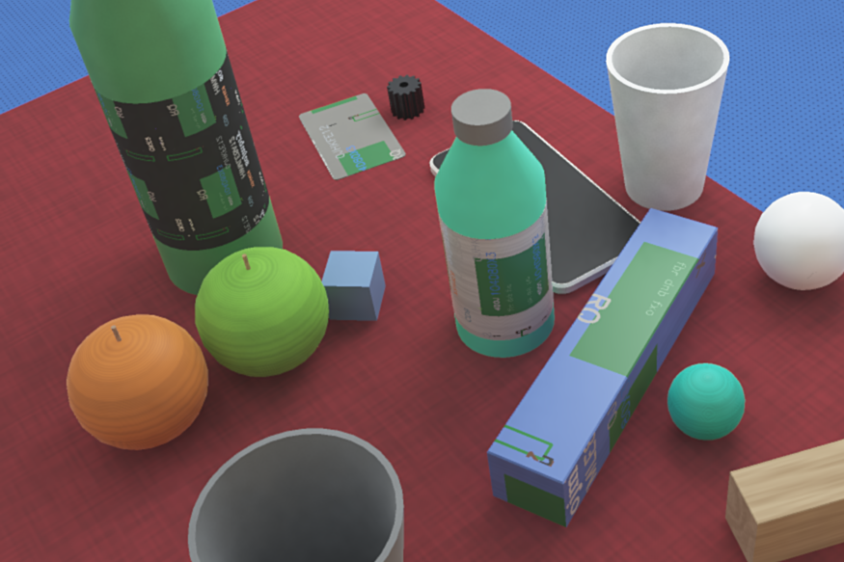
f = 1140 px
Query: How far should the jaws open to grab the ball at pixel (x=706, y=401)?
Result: About 3.8 cm
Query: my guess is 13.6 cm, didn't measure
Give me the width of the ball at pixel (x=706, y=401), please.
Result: About 3.8 cm
